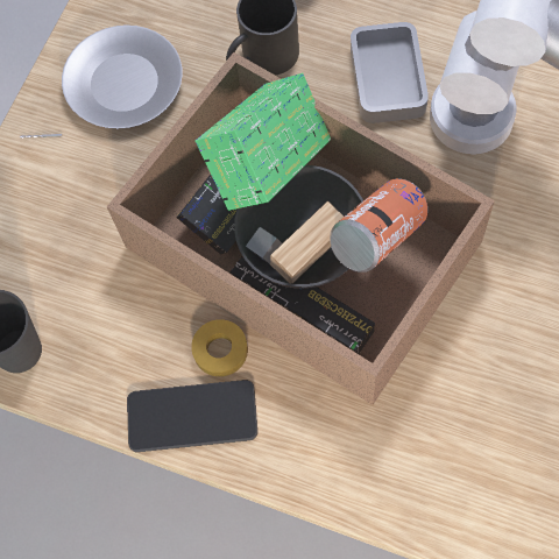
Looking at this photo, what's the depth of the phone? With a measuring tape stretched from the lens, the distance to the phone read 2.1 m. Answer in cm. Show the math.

Distance from the camera = 210.0 cm (as stated)
Answer: 210.0 cm
